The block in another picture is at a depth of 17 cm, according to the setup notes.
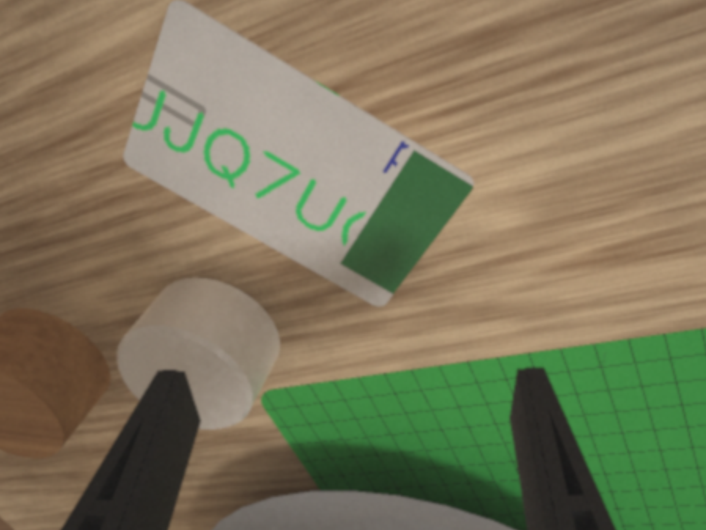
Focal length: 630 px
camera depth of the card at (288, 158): 16.8 cm
